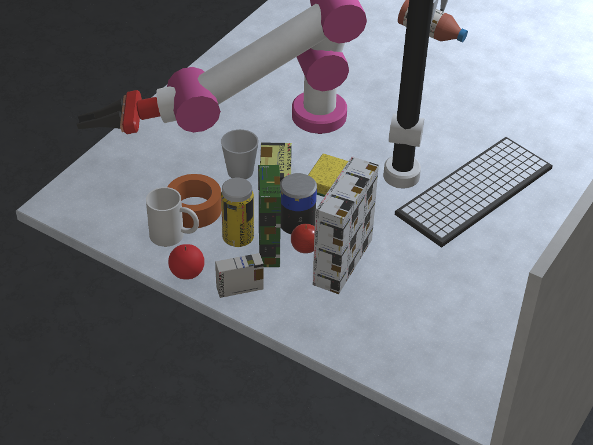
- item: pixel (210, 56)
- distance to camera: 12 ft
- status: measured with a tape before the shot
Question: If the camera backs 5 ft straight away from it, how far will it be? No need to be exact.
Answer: 17 ft.

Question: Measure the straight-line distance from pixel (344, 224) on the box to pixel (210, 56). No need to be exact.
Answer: 4 ft.

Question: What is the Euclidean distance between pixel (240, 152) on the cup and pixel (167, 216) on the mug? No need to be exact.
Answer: 1 ft.

